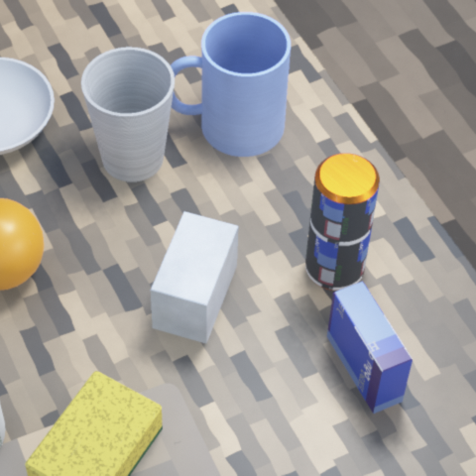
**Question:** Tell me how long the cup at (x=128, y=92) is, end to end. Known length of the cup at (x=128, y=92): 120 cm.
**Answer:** 120 cm can't be right. It looks like about 123 mm.

